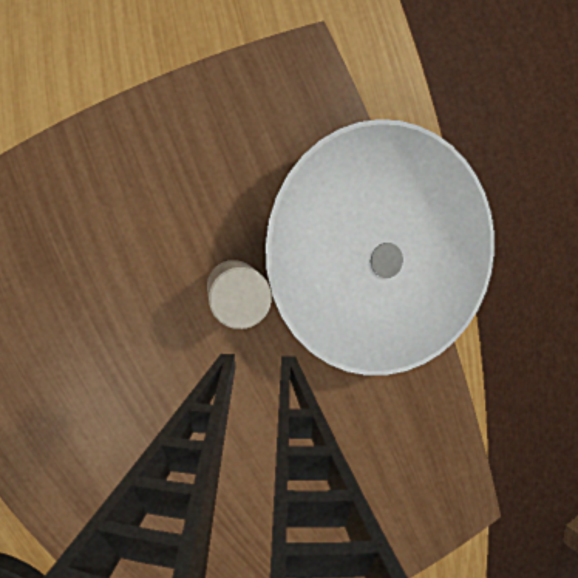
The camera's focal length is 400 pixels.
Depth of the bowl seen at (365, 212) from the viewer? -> The range from the camera to the bowl seen at (365, 212) is 26.3 centimeters.
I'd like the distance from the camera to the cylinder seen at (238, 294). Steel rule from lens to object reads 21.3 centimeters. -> In camera coordinates, the cylinder seen at (238, 294) has a depth of 21.3 centimeters.
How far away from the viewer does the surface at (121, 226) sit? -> The scene depth at the surface at (121, 226) is 23.4 centimeters.
